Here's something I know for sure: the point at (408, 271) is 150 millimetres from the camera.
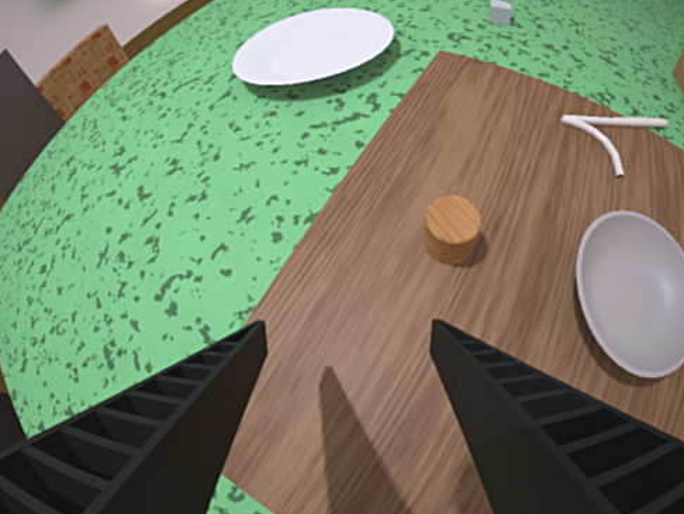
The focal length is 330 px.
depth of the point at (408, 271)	150 millimetres.
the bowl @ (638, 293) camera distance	118 millimetres.
